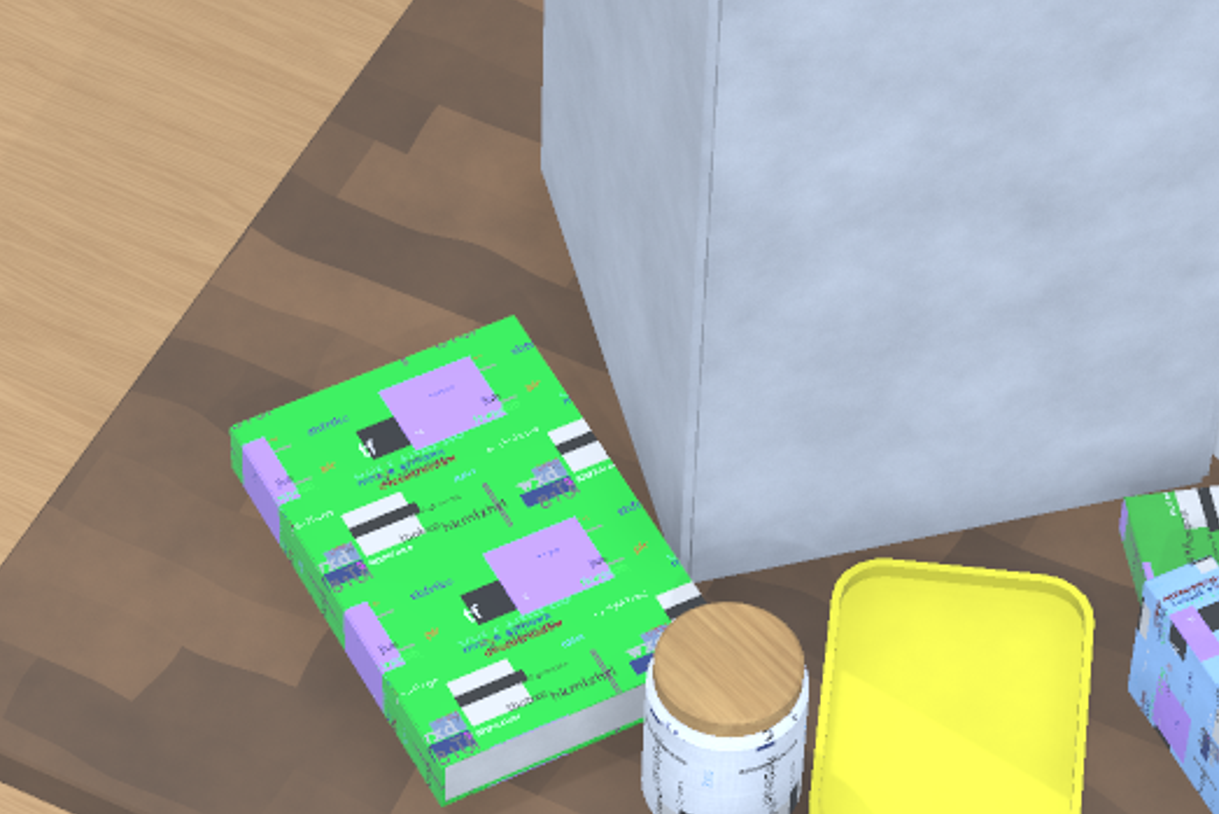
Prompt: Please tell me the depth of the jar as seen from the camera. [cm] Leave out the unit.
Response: 279

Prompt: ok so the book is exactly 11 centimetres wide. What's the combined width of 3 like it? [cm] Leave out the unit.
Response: 33

